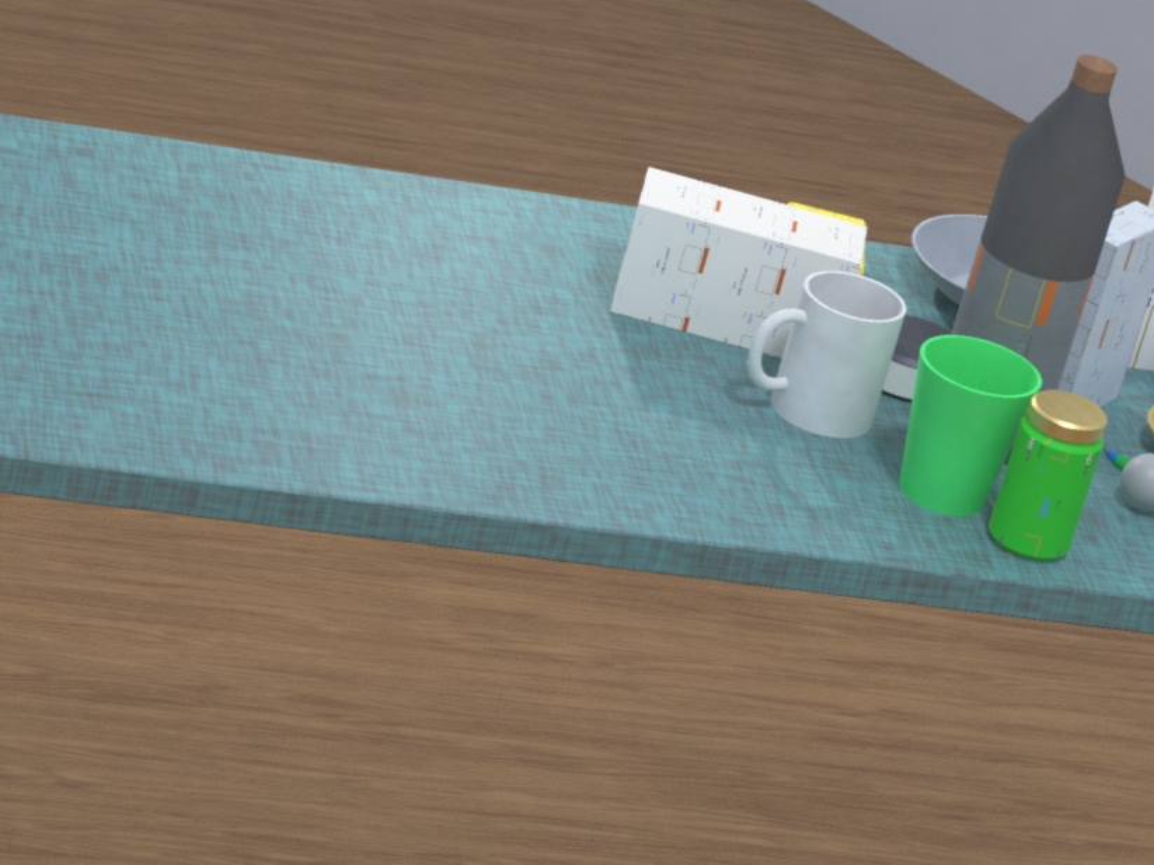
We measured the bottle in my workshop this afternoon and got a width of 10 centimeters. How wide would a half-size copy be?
5 centimeters.
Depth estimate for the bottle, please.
~421 centimeters.
